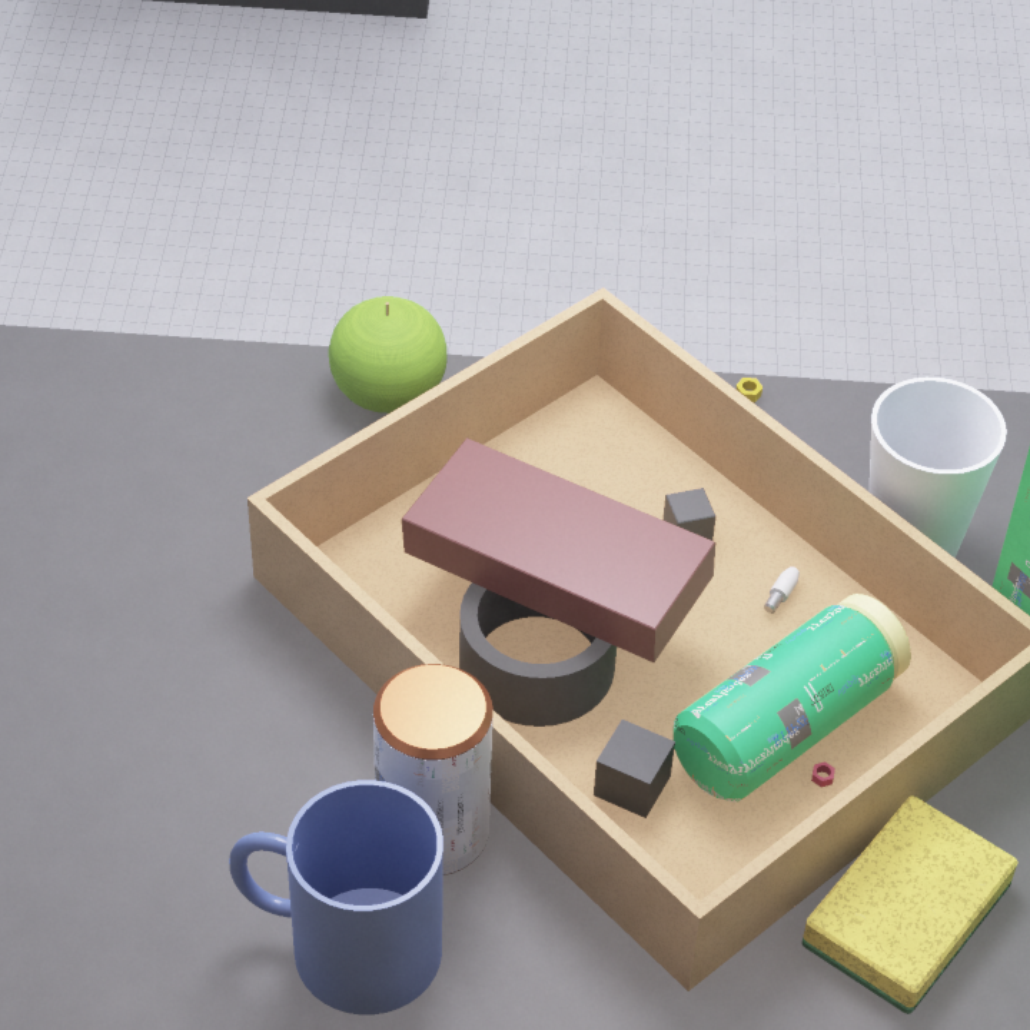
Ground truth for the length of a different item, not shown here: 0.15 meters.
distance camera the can 1.3 meters.
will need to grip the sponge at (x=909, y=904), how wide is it 0.08 meters.
